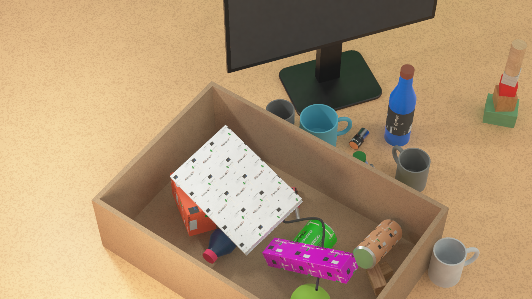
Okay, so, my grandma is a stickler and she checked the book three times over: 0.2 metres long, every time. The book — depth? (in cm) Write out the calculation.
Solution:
Physical size ≈ 20.0 cm (from the question)
Edge pixels: (198, 149), (275, 228)
Apparent size = sqrt((275 - 198)^2 + (228 - 149)^2) = 110 px
Focal length ≈ 980 px
Distance = focal length * physical size / apparent size = 980 * 20.0 / 110 = 178.2 cm
